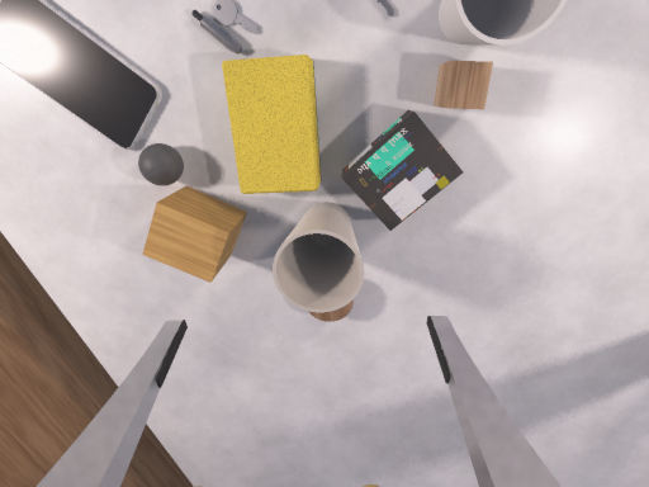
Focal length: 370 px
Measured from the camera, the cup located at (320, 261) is 14.2 in away.
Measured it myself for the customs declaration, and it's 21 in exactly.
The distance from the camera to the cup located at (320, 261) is 21 in.
